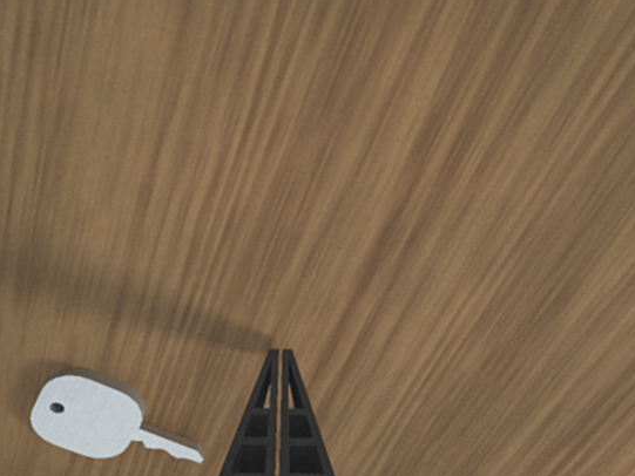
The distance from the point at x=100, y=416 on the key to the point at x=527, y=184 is 125 mm.
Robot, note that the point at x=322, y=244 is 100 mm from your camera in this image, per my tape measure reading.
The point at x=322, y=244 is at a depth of 100 mm.
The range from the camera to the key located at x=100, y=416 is 112 mm.
